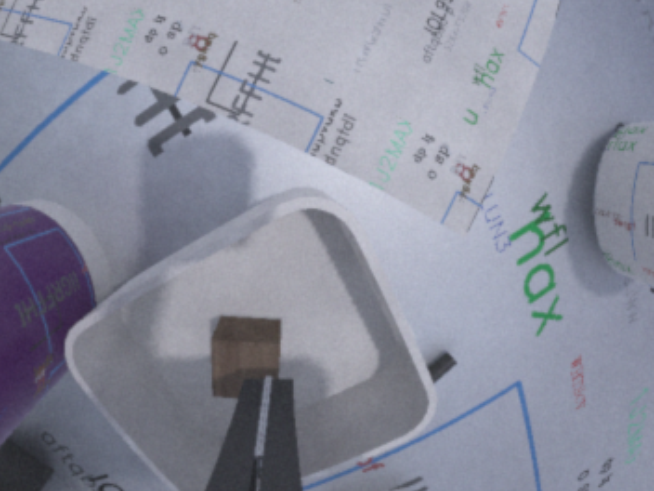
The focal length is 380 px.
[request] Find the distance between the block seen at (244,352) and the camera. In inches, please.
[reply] 4.4
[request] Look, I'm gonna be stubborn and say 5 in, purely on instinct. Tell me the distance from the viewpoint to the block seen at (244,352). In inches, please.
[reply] 4.4
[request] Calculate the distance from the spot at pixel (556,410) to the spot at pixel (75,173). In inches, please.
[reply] 10
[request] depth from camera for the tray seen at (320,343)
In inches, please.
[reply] 5.5
